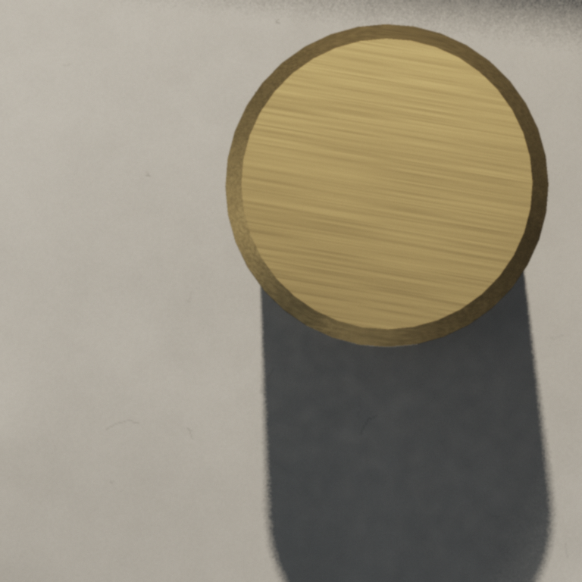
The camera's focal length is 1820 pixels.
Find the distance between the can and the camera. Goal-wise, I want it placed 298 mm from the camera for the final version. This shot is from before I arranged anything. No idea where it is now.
414 mm

